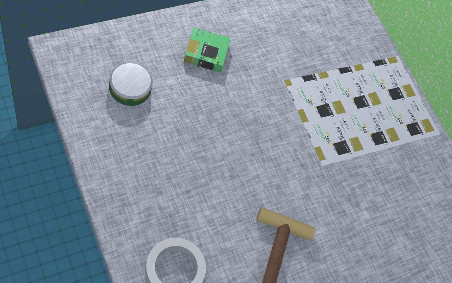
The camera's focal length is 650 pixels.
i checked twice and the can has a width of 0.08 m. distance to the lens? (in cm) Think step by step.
True size ≈ 8.0 cm (given)
Edges: (109, 82), (152, 86)
Size in pixels = √((152 - 109)² + (86 - 82)²) = 43 px
Depth = focal length · true size / size in pixels = 650 · 8.0 / 43 = 120.9 cm
